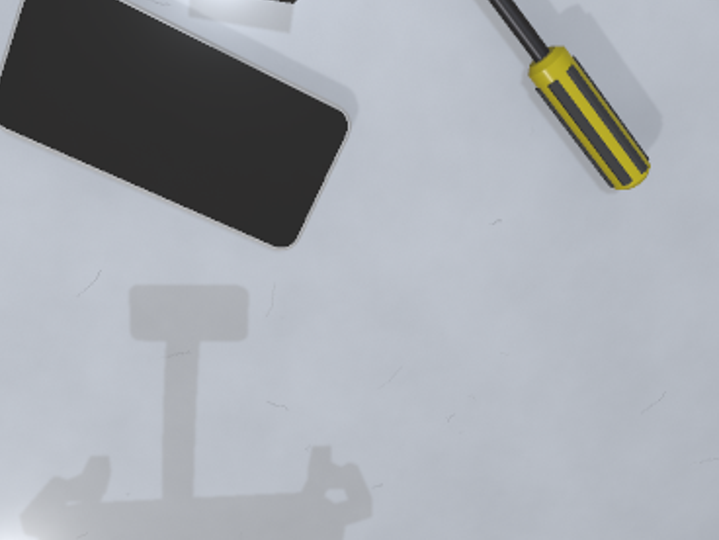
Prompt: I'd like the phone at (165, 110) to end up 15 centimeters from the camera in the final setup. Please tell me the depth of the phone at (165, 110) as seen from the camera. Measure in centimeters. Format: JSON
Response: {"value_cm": 32}

